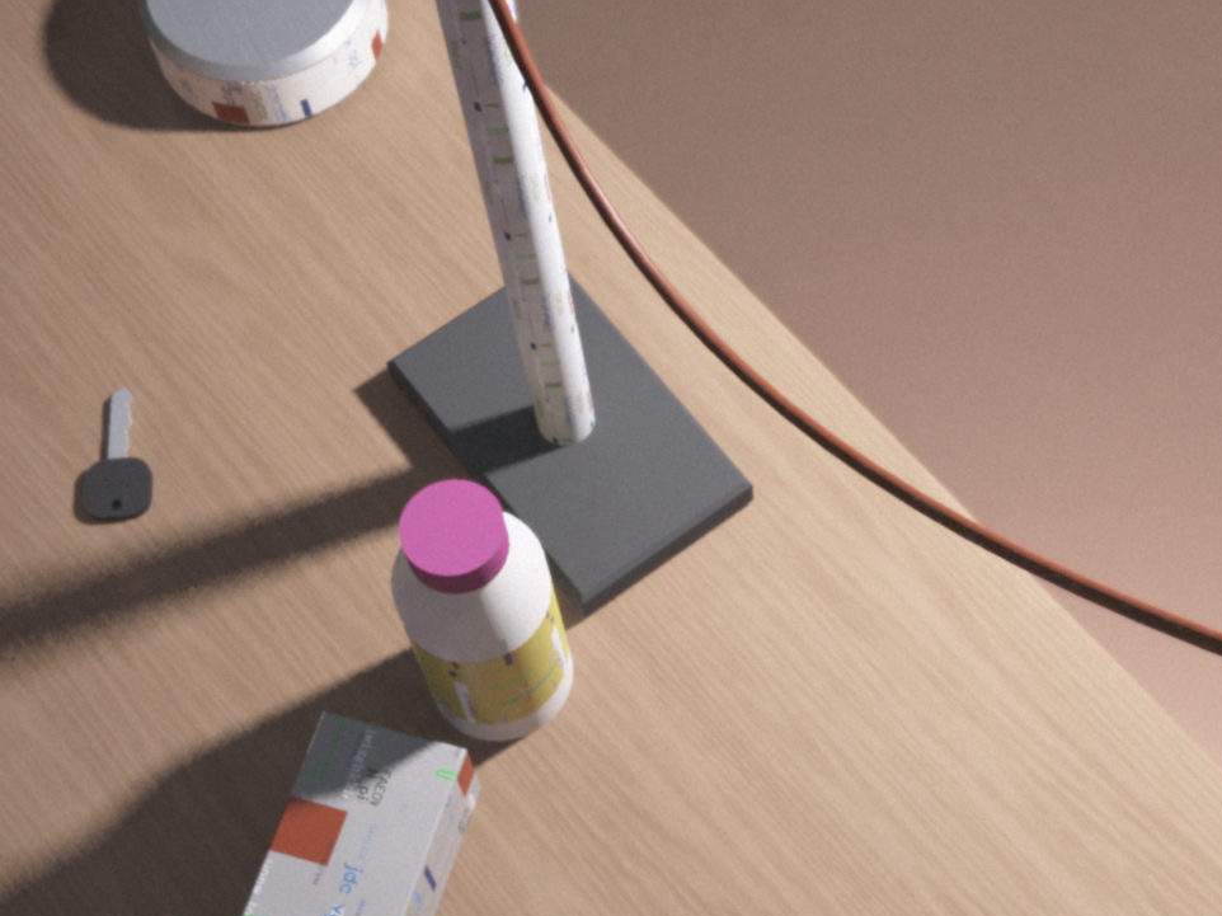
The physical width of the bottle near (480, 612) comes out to 44 mm.
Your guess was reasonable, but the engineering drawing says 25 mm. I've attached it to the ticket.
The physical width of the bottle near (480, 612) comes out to 25 mm.
